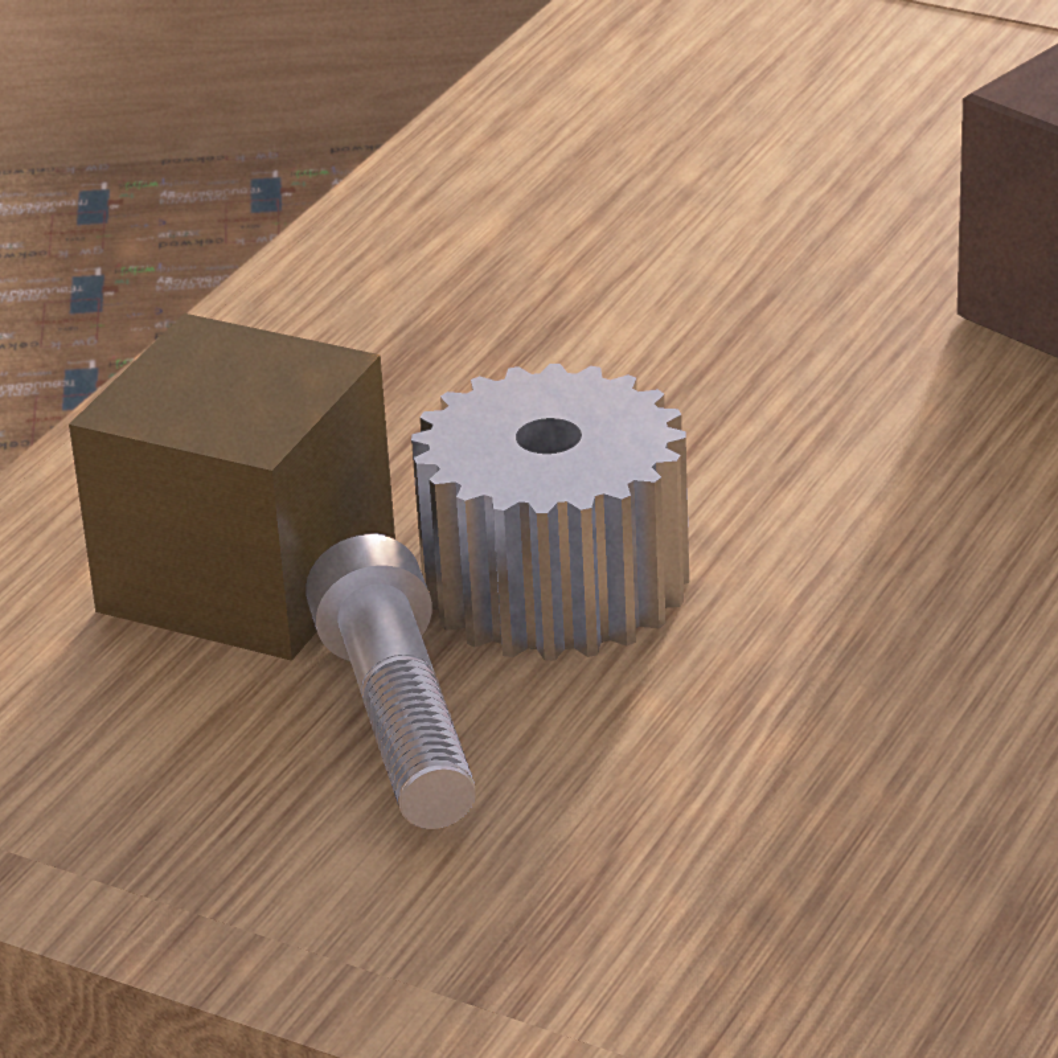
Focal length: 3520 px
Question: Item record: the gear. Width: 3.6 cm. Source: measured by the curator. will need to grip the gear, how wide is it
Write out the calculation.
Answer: True size ~ 3.6 cm (as stated)
So the width is 3.6 cm.
